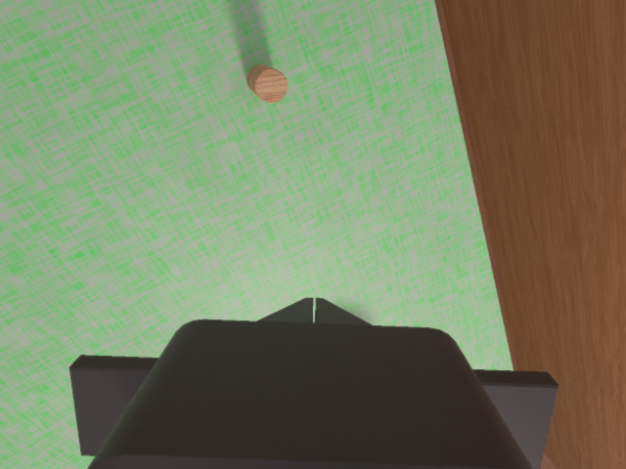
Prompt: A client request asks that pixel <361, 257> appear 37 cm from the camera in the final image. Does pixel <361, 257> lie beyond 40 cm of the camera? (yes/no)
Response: Yes.

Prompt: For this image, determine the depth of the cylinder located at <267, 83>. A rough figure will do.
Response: Its depth is about 32 cm.

